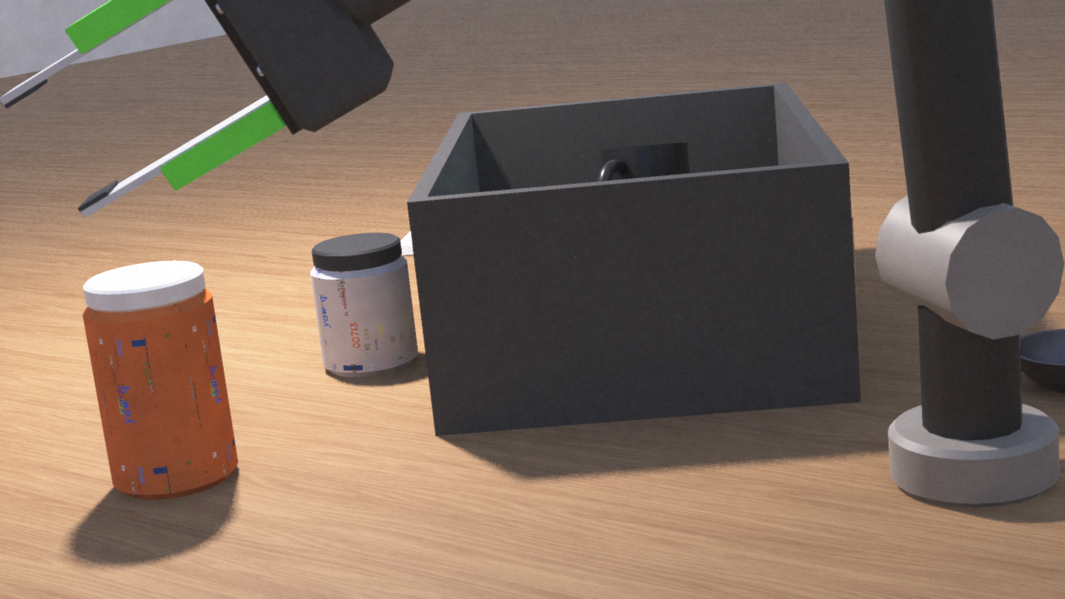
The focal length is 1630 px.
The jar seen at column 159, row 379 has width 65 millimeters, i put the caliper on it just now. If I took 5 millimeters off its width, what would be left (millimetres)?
60 millimeters

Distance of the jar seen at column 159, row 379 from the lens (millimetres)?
825 millimeters

